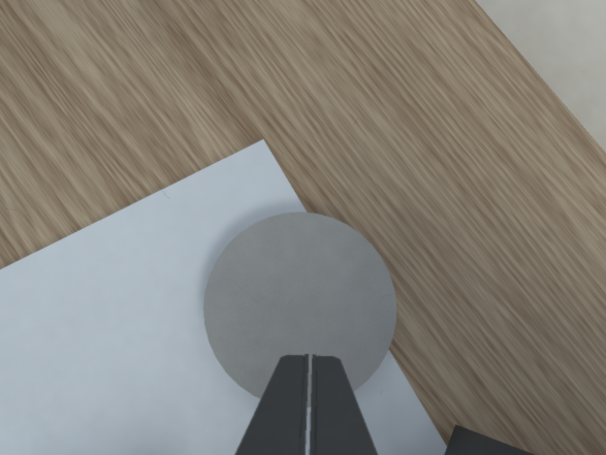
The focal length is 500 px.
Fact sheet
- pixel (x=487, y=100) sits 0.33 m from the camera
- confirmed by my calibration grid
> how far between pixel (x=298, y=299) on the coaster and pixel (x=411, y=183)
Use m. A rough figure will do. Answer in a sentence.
The direct distance between pixel (x=298, y=299) on the coaster and pixel (x=411, y=183) works out to 0.1 m.
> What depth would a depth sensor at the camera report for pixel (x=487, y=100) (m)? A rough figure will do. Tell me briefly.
The distance between the lens and pixel (x=487, y=100) is 0.33 m.
